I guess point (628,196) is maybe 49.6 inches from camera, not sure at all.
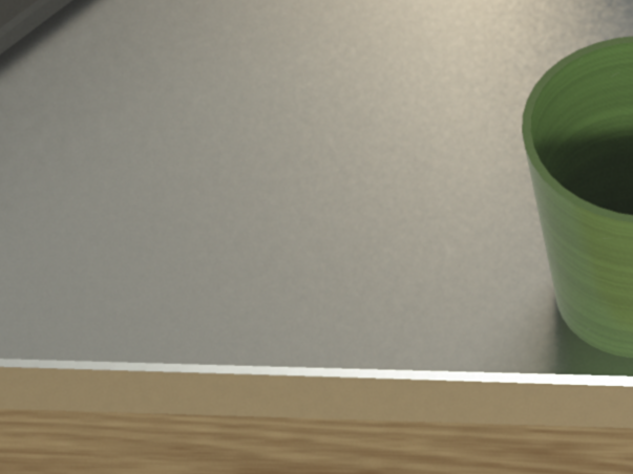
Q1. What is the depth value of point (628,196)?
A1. 31.5 inches

